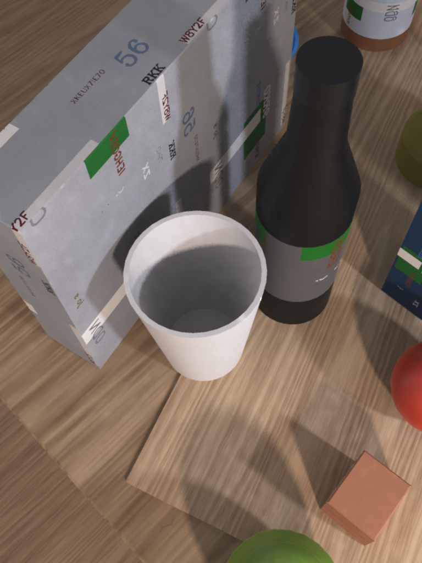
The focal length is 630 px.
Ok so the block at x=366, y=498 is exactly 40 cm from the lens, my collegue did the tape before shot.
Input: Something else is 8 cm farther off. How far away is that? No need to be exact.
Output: 48 cm
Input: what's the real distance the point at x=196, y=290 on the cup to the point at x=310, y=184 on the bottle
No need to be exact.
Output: ~16 cm
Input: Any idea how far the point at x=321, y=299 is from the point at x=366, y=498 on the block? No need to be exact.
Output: ~14 cm
